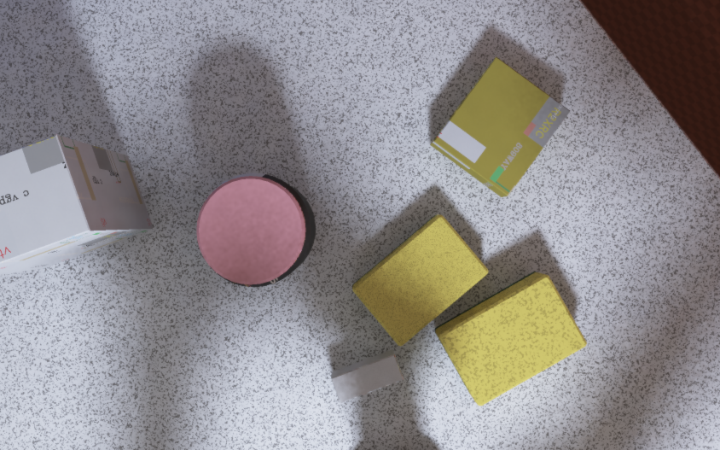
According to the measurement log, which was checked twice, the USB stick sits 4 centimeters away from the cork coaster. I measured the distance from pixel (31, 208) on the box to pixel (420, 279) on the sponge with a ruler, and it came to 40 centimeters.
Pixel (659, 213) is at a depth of 89 centimeters.
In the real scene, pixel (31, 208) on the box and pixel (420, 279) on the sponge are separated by 40 centimeters, point to point.
